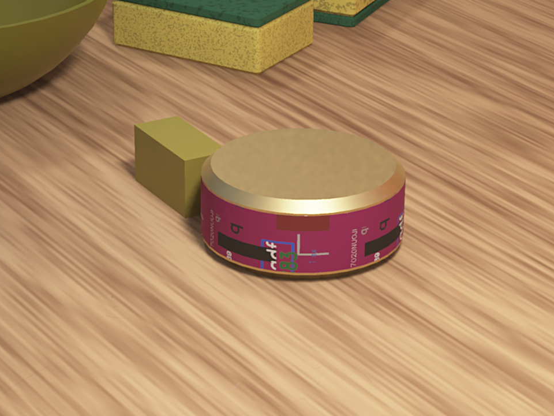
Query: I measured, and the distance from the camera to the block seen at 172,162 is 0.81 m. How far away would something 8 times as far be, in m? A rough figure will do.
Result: 6.48 m
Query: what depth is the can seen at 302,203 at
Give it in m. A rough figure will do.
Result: 0.74 m
